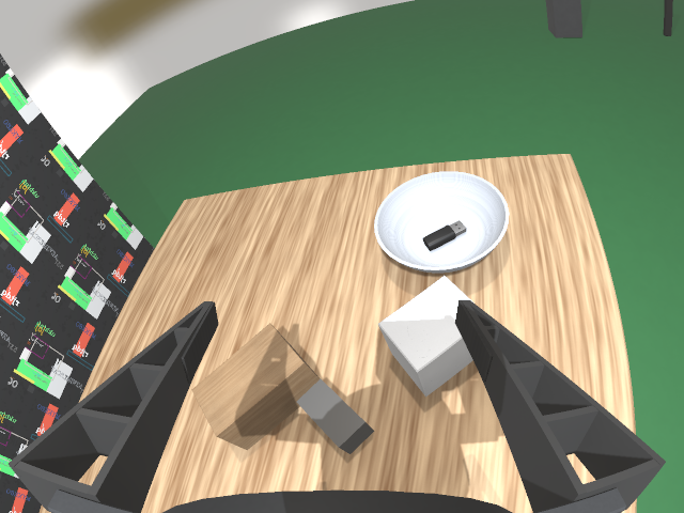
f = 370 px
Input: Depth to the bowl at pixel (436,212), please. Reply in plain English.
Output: 13.8 inches.
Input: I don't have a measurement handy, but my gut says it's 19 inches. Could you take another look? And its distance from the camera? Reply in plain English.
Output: The camera is 13.8 inches from the bowl at pixel (436,212).
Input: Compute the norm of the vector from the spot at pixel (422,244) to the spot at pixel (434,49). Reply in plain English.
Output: It's about 101.9 inches.
